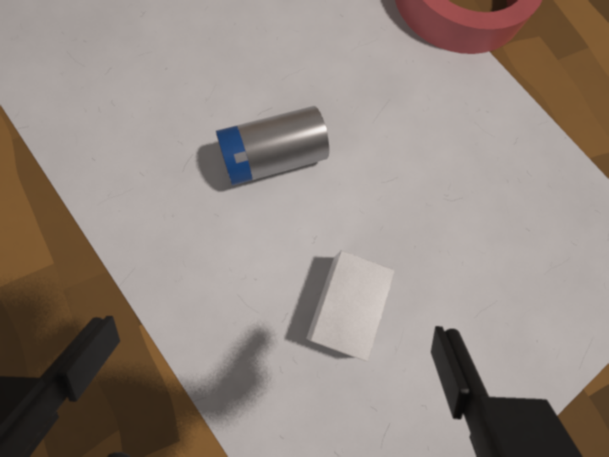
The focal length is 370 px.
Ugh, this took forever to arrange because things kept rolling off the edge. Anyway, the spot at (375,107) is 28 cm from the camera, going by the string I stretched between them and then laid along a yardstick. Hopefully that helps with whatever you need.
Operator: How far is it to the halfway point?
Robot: 14 cm
